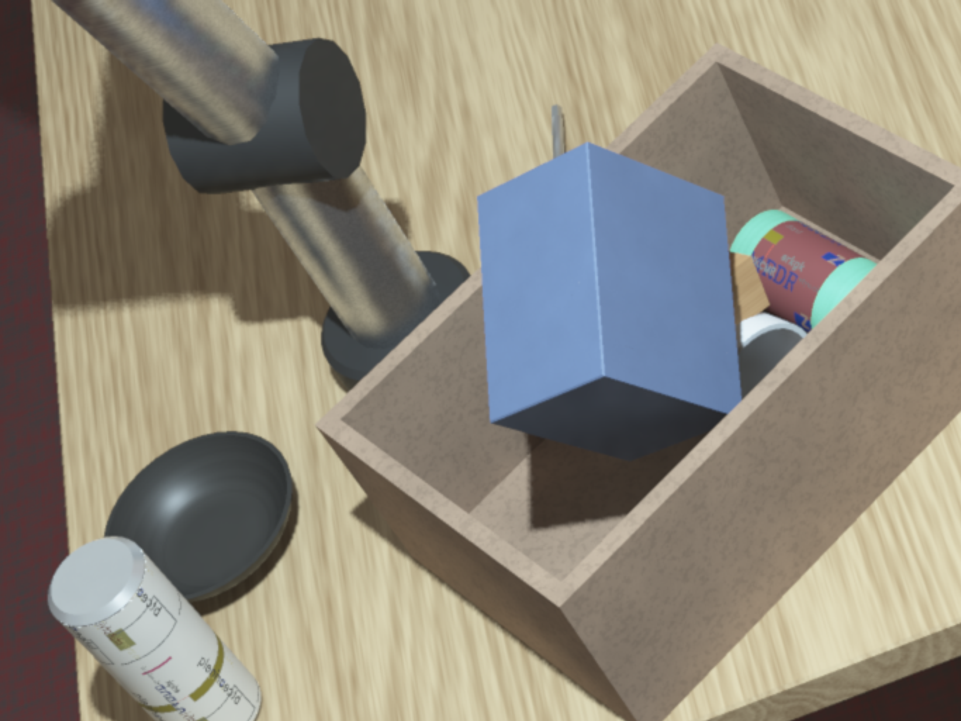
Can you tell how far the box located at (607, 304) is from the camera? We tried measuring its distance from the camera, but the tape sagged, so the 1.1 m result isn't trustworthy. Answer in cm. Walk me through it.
Real size ≈ 12.2 cm
Edge pixels: (485, 309), (730, 294)
Size in pixels = sqrt((730 - 485)^2 + (309 - 294)^2) = 245 px
Focal length ≈ 2580 px
Depth = focal length * real size / size in pixels = 2580 * 12.2 / 245 = 128.5 cm
